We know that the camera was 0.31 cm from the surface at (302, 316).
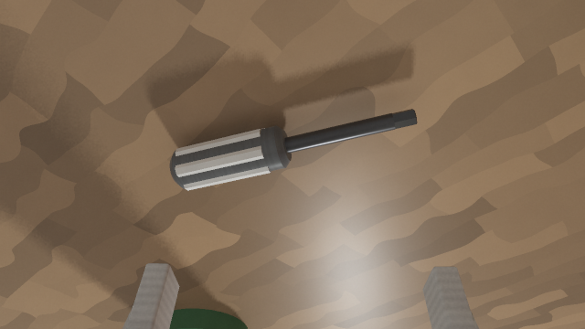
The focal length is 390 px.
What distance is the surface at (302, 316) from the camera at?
0.31 cm can't be right. It looks like about 34.7 cm.
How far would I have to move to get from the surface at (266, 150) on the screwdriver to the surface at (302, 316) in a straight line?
22.2 cm
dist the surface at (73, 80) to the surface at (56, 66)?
0.9 cm
